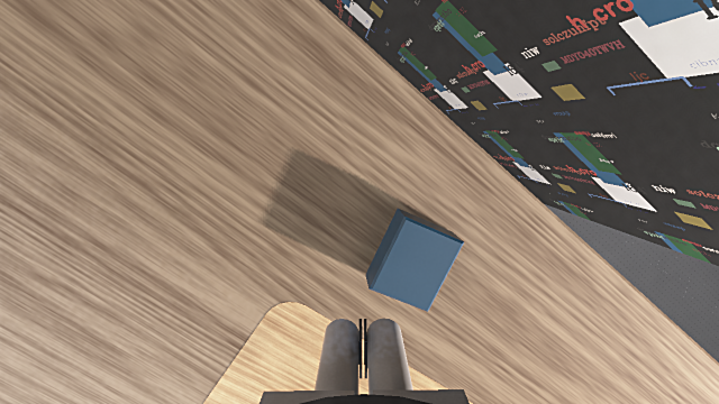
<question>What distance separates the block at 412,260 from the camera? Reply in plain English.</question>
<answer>About 6.9 in.</answer>
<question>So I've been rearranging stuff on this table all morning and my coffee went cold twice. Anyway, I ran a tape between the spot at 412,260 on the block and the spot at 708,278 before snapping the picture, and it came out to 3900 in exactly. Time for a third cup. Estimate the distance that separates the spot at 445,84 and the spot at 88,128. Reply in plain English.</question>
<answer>I'd say 28.6 in.</answer>
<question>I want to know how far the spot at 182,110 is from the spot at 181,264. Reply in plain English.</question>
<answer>My estimate is 3.1 in.</answer>
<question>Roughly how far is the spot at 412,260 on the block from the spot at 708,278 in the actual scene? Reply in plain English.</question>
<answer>Roughly 63.6 in. The 3900 in figure must have the wrong number or unit.</answer>
